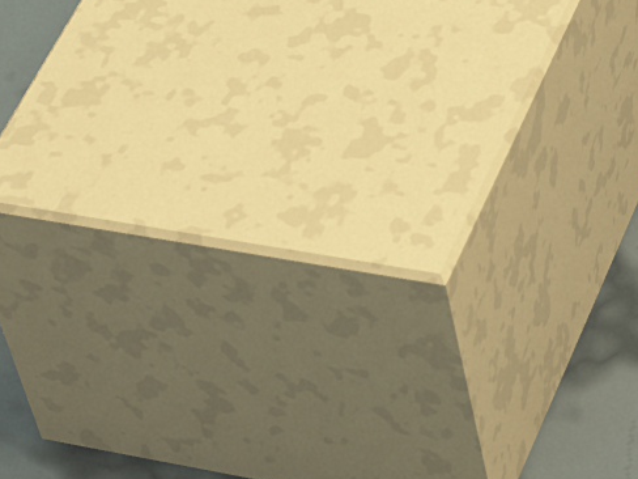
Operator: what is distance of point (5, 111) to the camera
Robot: 44.5 cm
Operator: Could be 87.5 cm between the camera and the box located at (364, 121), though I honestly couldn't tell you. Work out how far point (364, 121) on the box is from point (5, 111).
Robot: 8.8 cm
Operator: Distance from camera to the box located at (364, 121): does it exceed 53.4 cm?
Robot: No
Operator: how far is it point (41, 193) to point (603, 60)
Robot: 6.8 cm
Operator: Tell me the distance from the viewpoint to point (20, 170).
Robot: 37.4 cm
